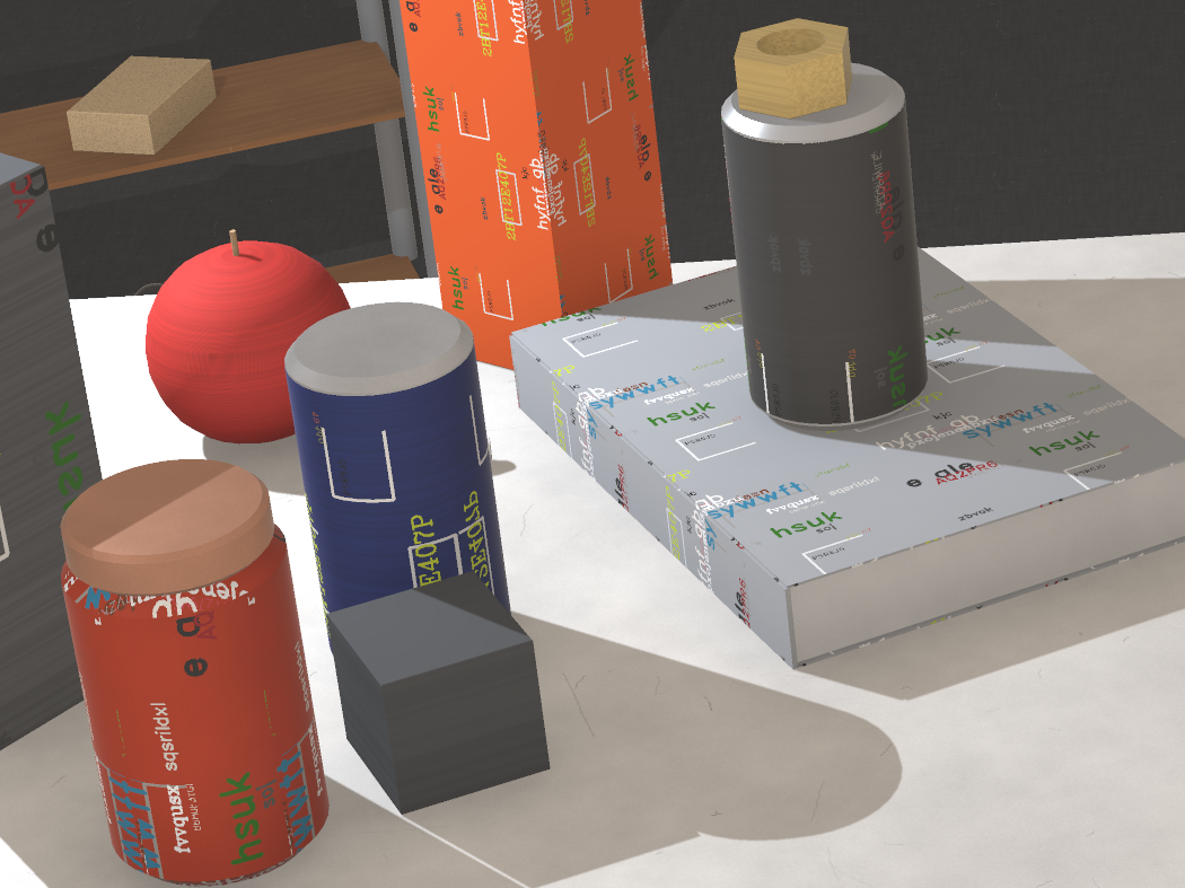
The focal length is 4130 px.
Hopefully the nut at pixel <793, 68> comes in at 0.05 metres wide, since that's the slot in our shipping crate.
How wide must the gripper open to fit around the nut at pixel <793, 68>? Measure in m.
about 0.04 metres
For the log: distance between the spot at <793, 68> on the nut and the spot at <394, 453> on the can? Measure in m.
about 0.2 metres
